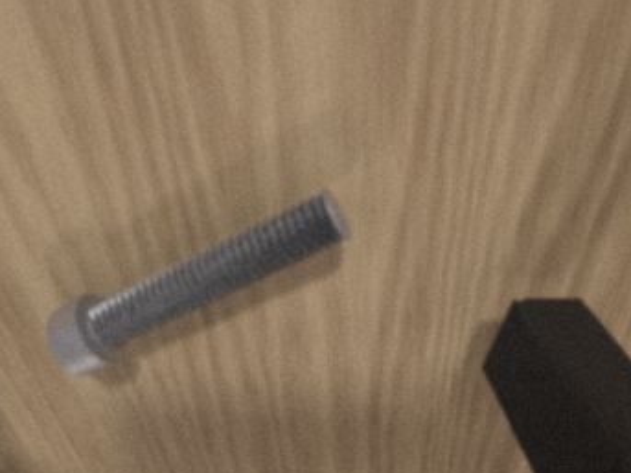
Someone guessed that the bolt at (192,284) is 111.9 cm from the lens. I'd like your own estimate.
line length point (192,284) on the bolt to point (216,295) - 0.4 cm
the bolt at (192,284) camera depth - 8.5 cm
